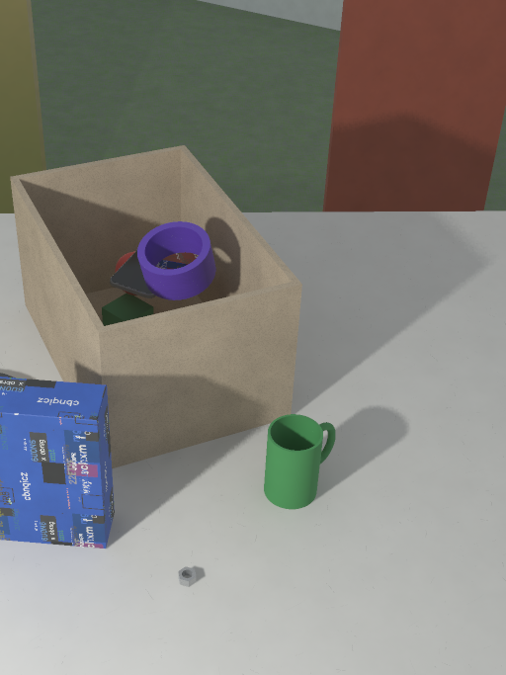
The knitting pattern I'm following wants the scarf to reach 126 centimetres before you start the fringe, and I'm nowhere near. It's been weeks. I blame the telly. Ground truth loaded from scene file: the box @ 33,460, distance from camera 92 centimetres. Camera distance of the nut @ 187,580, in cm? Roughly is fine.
95 centimetres
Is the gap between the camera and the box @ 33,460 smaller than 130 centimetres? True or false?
True
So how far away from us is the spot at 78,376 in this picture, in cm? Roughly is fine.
109 centimetres
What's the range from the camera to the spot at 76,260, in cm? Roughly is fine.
127 centimetres
